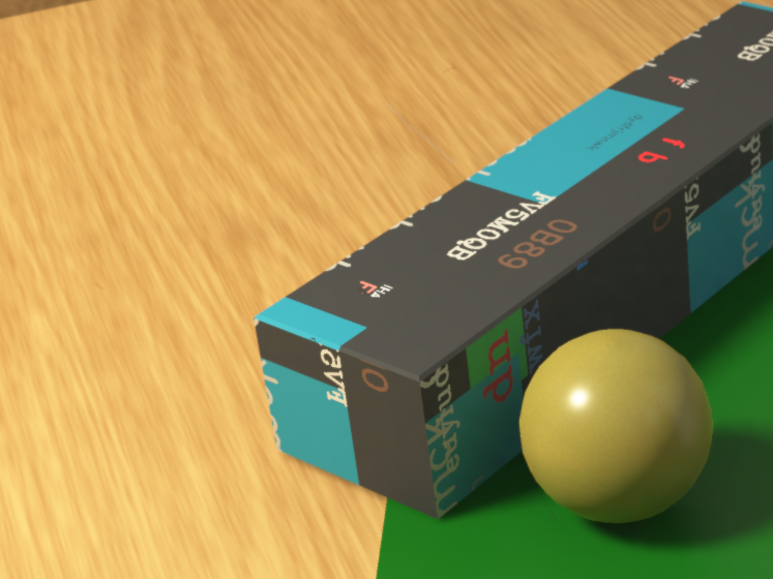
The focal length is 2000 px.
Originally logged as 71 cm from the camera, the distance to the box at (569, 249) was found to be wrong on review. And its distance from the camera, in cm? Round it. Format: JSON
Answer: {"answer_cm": 44}
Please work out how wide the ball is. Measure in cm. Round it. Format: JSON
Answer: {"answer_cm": 4}
